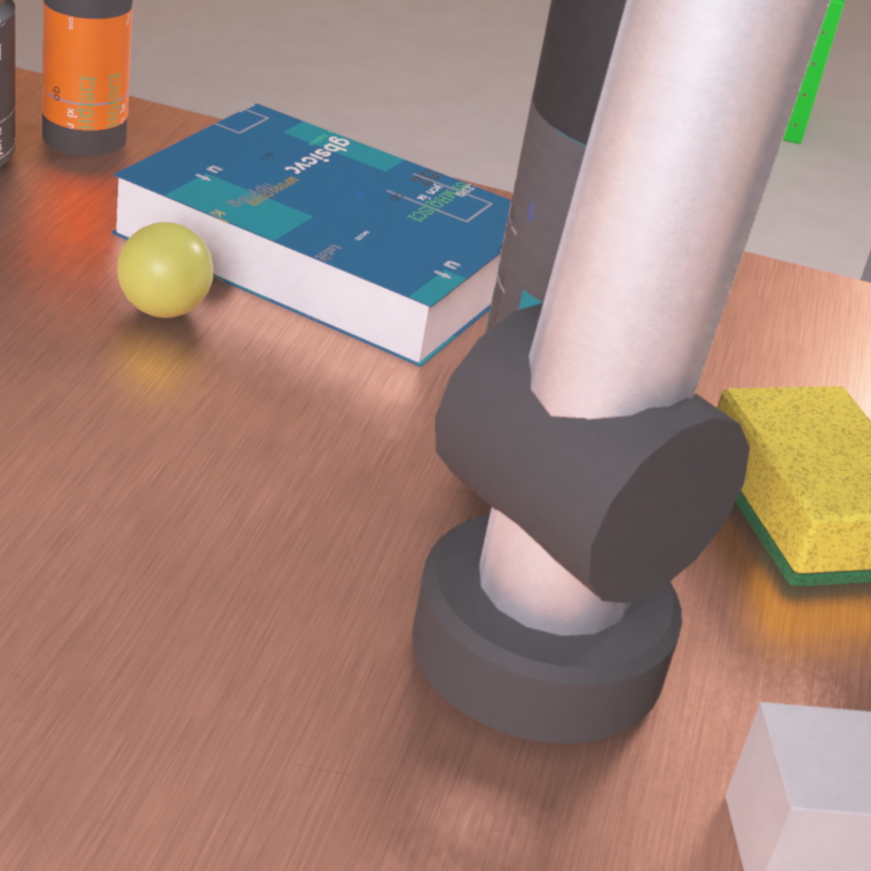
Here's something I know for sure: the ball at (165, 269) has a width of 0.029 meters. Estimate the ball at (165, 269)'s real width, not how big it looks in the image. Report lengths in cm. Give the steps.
True span: about 2.9 cm (your figure)
There's nothing to calculate: the width is 2.9 cm.
